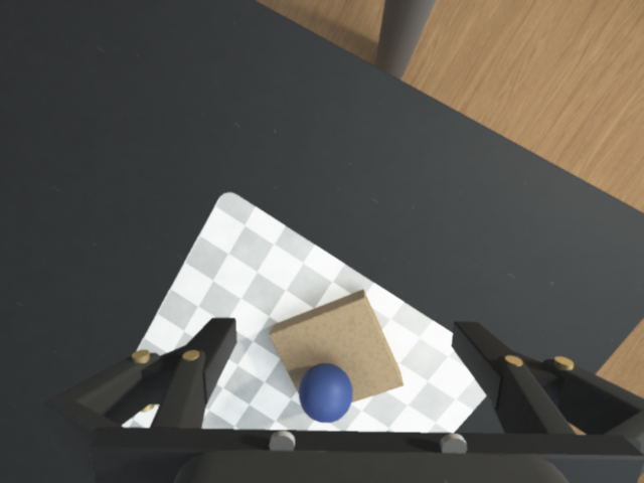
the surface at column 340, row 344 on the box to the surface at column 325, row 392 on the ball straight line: 0.058 m.
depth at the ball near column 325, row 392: 0.305 m.
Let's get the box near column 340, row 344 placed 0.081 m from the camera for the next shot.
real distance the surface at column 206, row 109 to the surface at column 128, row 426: 0.436 m.
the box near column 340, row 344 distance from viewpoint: 0.35 m.
